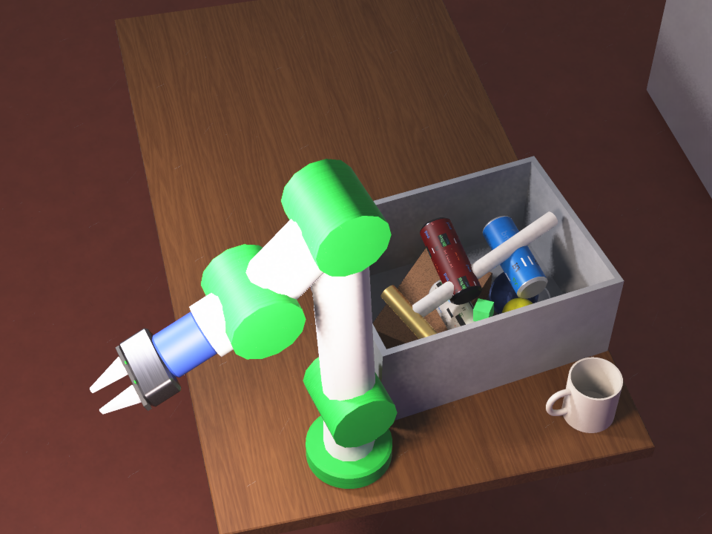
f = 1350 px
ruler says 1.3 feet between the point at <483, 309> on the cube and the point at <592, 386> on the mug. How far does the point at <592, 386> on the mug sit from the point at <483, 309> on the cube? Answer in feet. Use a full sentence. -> The direct distance between the point at <483, 309> on the cube and the point at <592, 386> on the mug works out to 1.3 feet.
